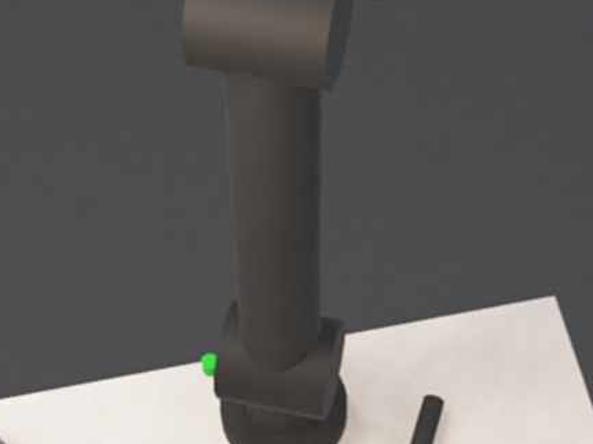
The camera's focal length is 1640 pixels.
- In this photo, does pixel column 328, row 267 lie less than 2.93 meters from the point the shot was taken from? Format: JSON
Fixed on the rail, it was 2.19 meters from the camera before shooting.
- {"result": true}
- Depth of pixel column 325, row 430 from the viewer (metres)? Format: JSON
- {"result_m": 1.3}
